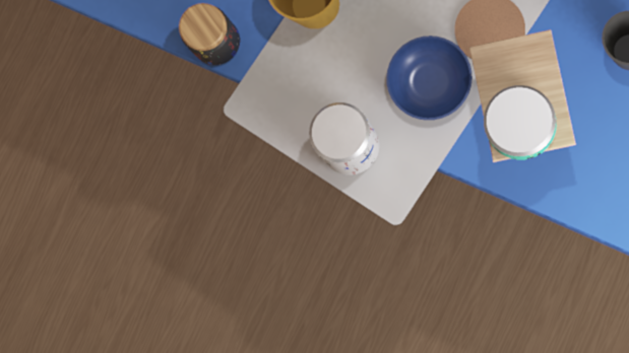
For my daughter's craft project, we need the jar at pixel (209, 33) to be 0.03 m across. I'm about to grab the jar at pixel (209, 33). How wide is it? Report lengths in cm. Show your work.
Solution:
Depth ≈ 291.9 cm
Edge pixels: (192, 51), (227, 16)
Span in pixels = √((227 - 192)² + (51 - 16)²) = 49 px
Focal length ≈ 2380 px
Physical span = depth × span in pixels / focal length = 291.9 × 49 / 2380 = 6.0 cm
